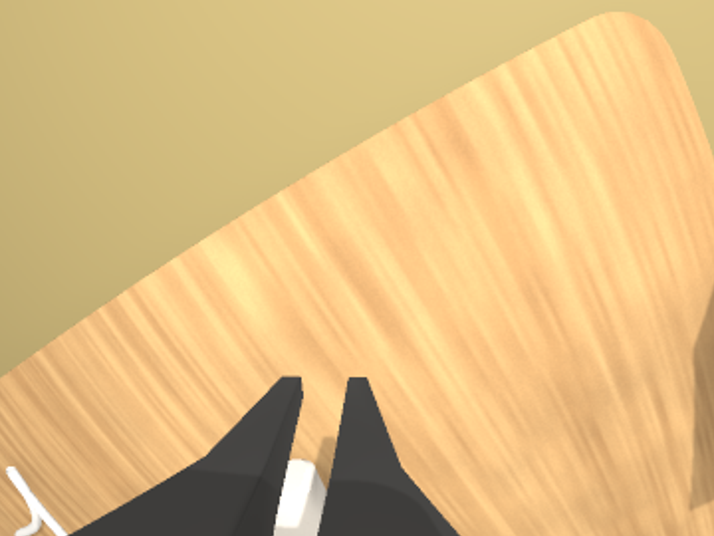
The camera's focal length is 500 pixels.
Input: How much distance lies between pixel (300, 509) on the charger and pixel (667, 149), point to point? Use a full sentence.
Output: Measured in 3D, the distance from pixel (300, 509) on the charger to pixel (667, 149) is 144 mm.
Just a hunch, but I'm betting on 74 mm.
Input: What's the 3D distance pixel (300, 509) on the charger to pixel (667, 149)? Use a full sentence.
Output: In the real scene, pixel (300, 509) on the charger and pixel (667, 149) are separated by 144 mm, point to point.
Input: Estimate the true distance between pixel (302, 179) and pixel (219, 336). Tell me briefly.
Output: Going straight from pixel (302, 179) to pixel (219, 336) covers 53 mm.
